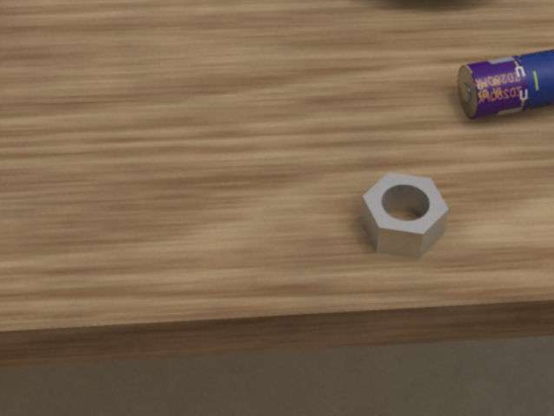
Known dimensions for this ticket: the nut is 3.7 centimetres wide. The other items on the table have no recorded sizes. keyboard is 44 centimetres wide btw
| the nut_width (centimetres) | 3.7 |
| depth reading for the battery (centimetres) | 62.2 |
